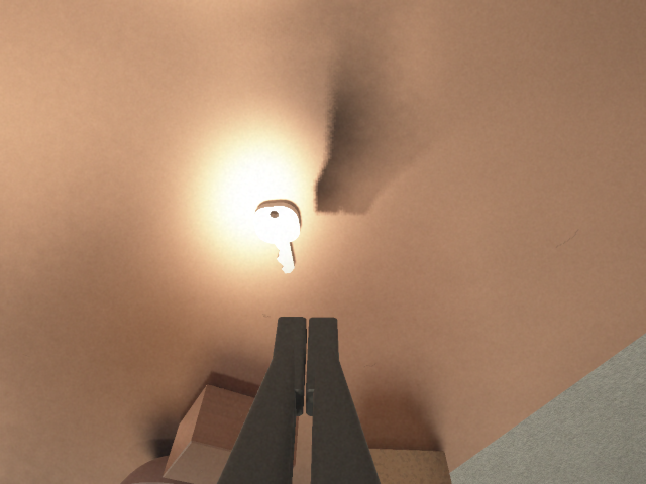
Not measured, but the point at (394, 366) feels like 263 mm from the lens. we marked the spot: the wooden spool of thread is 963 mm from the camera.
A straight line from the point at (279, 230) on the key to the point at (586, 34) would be 128 mm long.
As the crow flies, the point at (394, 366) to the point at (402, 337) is 30 mm.
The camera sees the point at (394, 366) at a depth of 229 mm.
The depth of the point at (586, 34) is 114 mm.
